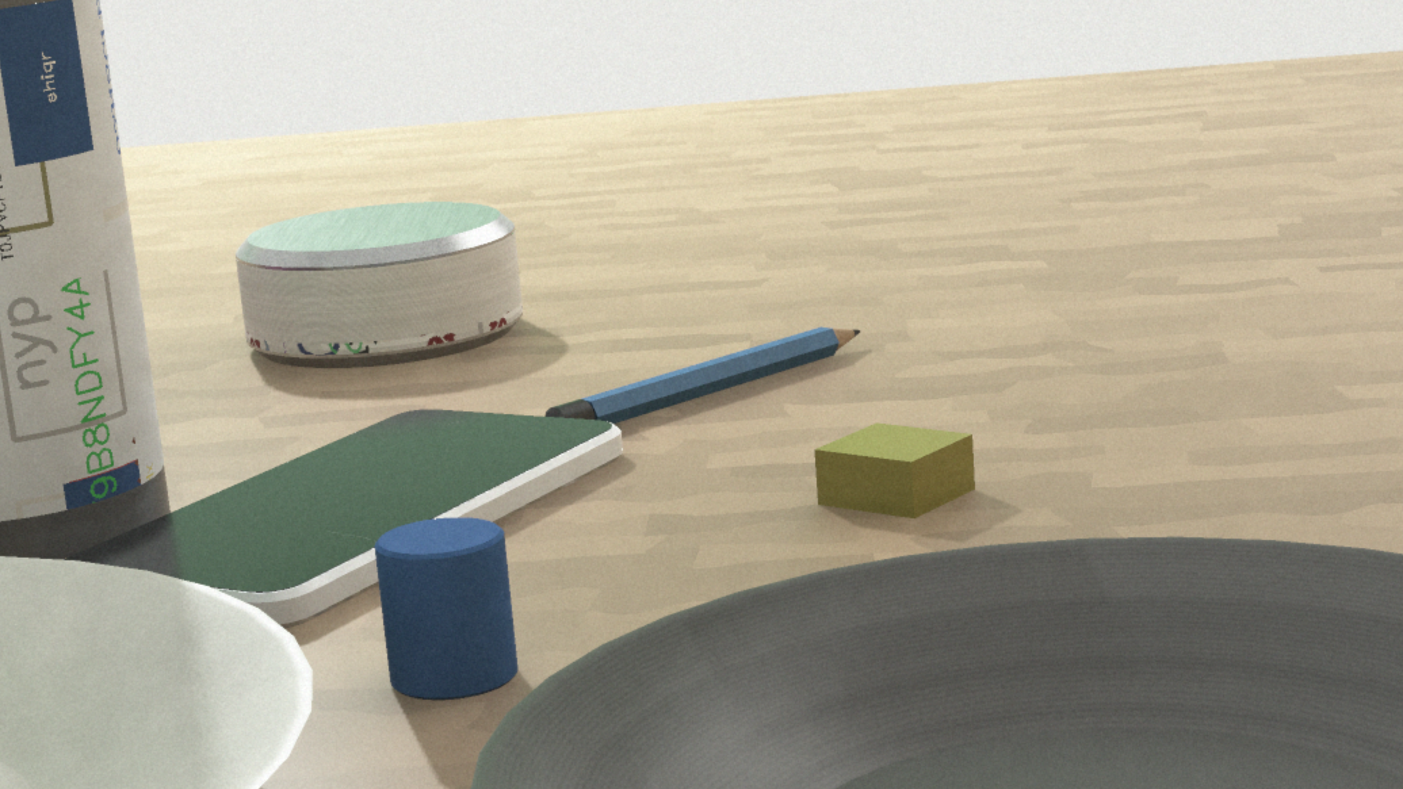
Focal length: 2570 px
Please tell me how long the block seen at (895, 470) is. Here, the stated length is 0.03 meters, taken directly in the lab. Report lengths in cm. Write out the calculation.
Real size = 3.0 cm (as stated)
Answer: 3.0 cm
